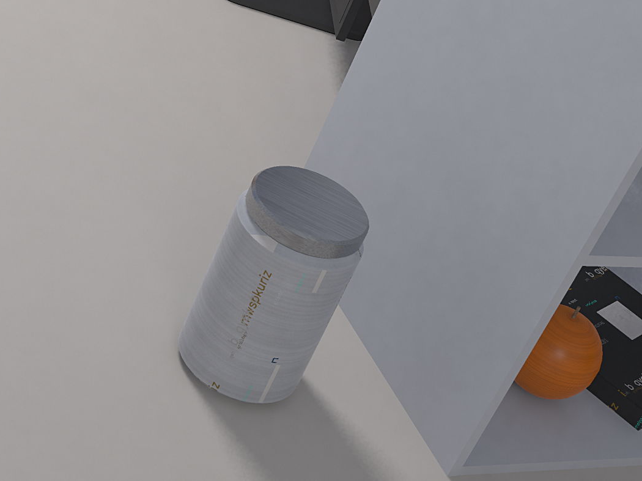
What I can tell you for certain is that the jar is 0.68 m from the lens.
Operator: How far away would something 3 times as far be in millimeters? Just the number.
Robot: 2040
